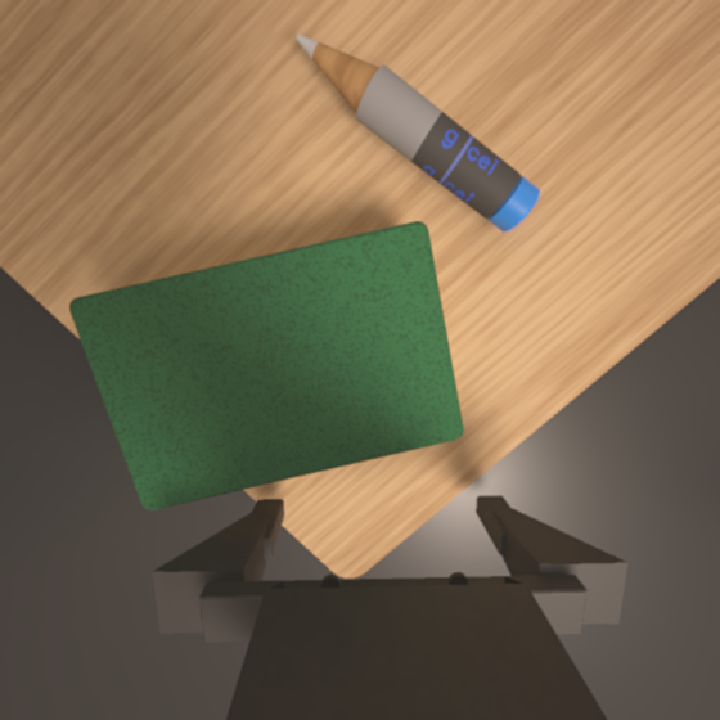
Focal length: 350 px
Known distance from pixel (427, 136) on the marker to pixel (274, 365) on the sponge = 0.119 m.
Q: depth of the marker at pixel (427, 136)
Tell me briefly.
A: 0.152 m.
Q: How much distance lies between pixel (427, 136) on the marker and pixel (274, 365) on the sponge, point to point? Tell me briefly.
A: From what you told me, 0.119 m.
